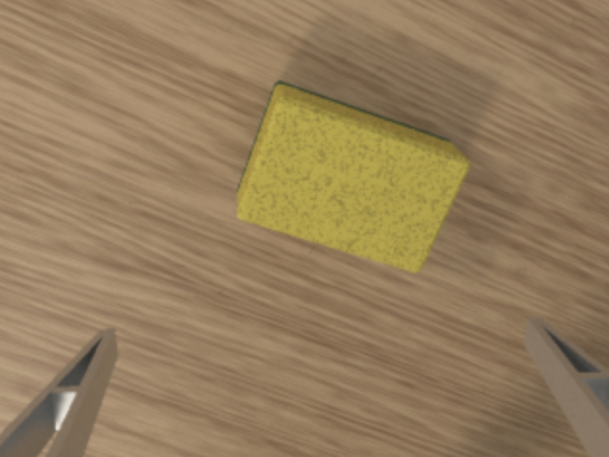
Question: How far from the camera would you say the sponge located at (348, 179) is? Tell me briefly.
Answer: The depth is 27.7 centimeters.

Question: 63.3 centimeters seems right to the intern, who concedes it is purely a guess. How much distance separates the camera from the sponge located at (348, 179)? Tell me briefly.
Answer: The camera is 27.7 centimeters from the sponge located at (348, 179).

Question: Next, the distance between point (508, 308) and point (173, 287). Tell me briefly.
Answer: Roughly 17 centimeters in a straight line.

